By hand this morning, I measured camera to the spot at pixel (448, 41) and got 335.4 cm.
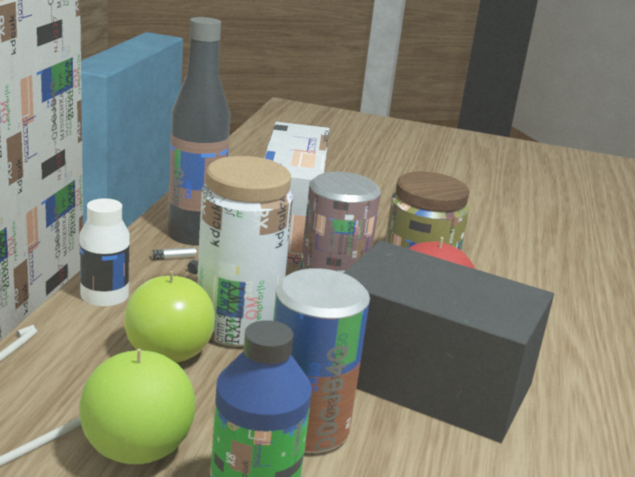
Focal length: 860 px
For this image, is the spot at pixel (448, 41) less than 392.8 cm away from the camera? Yes.
